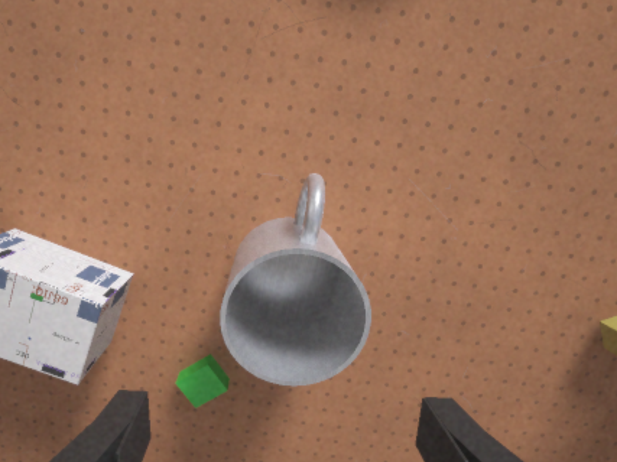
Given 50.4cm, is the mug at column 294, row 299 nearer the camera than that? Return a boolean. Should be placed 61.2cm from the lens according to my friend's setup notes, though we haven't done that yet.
True.
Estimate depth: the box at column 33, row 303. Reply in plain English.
In camera coordinates, the box at column 33, row 303 has a depth of 22.8cm.
